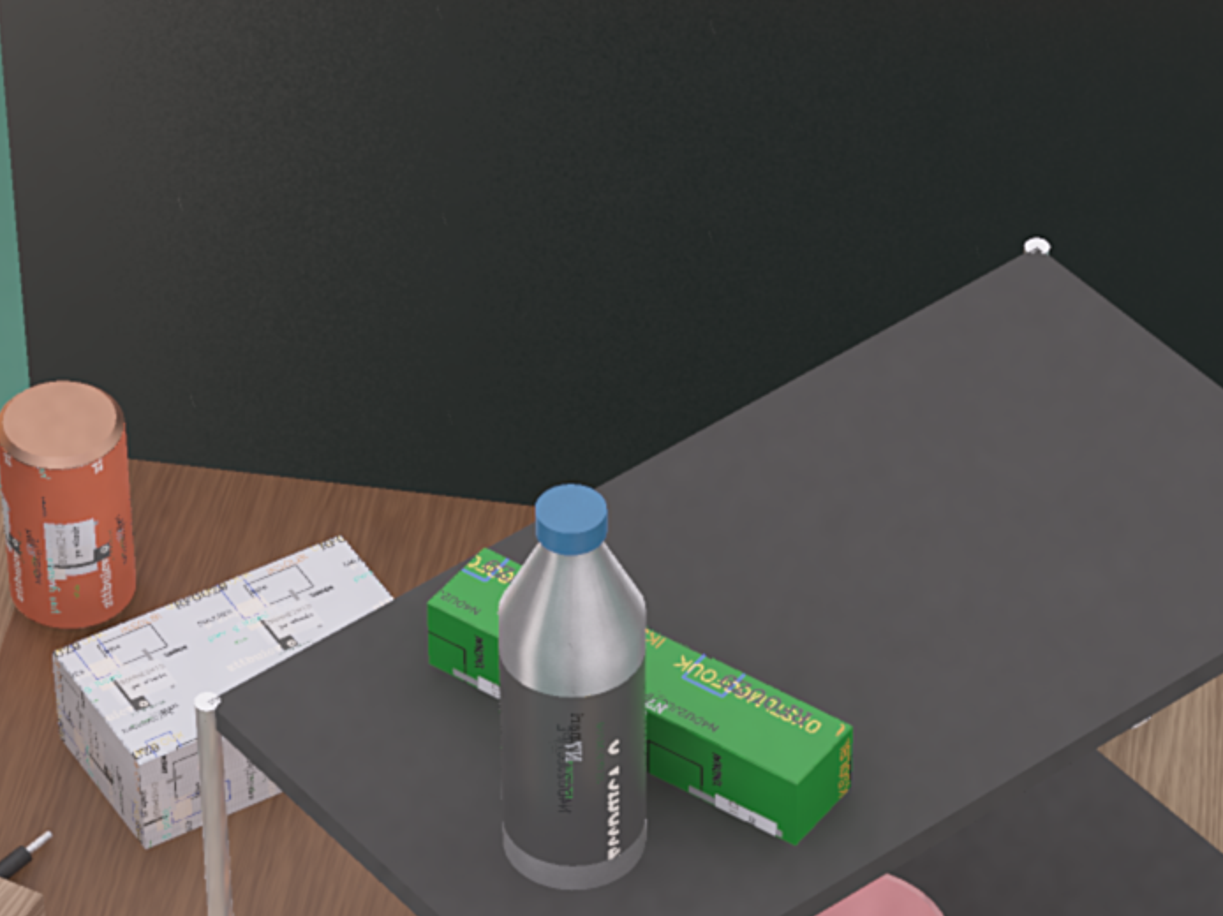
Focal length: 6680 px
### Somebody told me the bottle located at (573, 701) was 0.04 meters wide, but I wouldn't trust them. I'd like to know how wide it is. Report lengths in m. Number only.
0.06

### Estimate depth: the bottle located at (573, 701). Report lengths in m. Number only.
2.84

